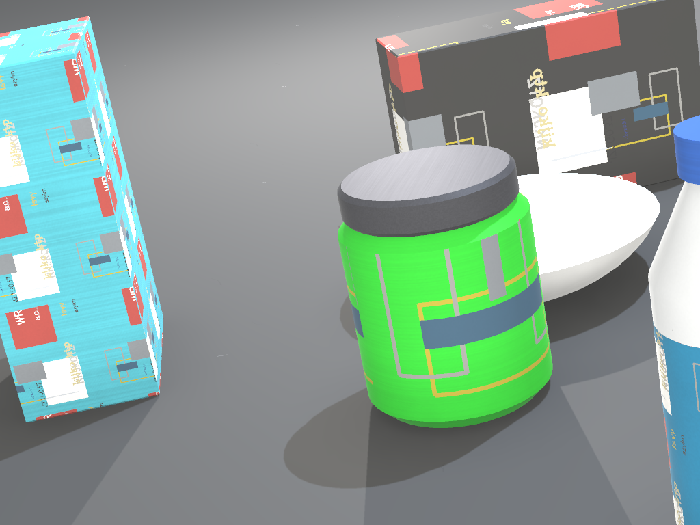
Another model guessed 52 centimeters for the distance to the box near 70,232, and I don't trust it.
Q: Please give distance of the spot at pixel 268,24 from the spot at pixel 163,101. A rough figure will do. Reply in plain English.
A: They're about 31 centimeters apart.
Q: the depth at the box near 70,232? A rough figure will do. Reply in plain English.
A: 62 centimeters from the camera.
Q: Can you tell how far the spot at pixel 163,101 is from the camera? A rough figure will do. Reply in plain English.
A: The spot at pixel 163,101 sits about 126 centimeters away.
